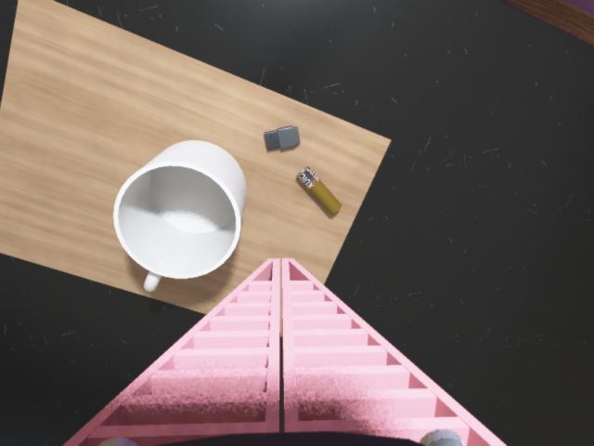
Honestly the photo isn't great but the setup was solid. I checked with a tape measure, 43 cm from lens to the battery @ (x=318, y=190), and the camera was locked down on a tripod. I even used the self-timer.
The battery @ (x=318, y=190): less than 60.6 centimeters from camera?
Yes.
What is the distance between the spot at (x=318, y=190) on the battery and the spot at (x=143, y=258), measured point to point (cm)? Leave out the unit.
18.2
